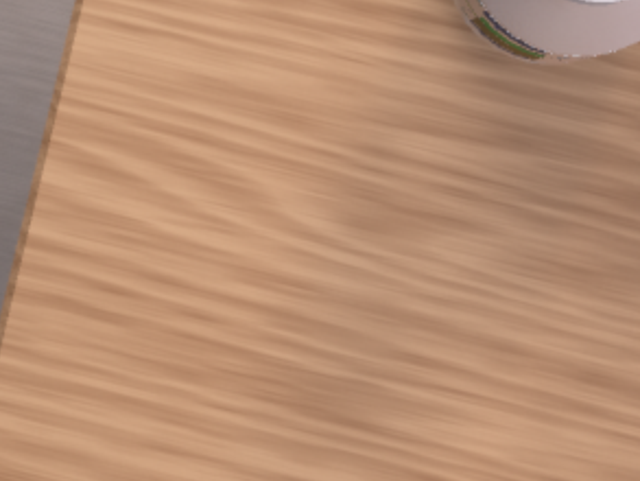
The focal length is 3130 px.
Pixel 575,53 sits 618 mm from the camera.
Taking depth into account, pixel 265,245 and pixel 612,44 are 117 mm apart.
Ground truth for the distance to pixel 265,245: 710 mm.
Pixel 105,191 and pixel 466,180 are 82 mm apart.
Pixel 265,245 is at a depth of 710 mm.
